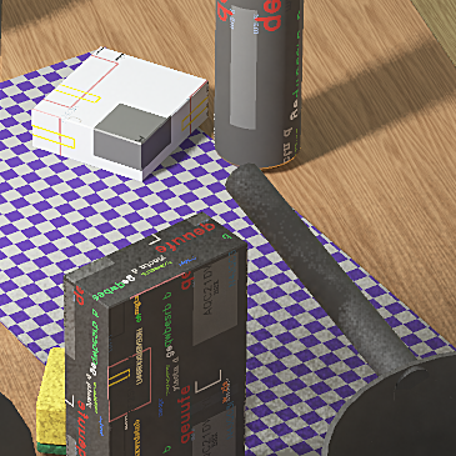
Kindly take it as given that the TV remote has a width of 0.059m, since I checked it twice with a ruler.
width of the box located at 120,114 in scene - 0.09m.
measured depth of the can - 2.43m.
